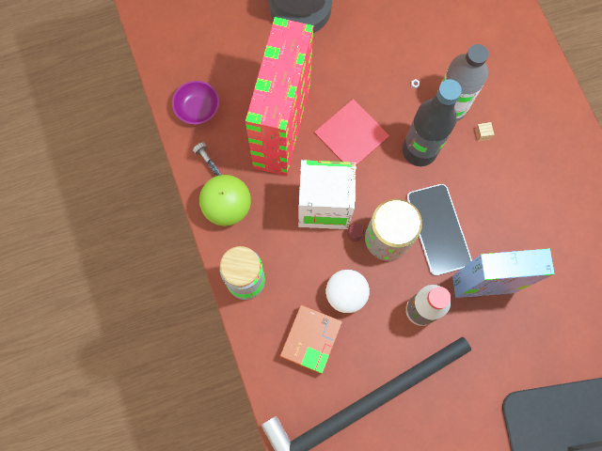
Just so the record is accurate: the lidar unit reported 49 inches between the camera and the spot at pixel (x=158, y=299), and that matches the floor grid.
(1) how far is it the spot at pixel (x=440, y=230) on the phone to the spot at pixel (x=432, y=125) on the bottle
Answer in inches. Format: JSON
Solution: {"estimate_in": 5.6}
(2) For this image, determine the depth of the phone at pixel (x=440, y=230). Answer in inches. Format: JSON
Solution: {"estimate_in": 32.1}
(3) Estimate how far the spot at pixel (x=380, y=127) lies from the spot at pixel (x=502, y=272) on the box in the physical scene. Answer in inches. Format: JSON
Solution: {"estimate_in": 10.2}
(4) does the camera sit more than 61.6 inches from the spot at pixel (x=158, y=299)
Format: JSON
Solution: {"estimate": false}
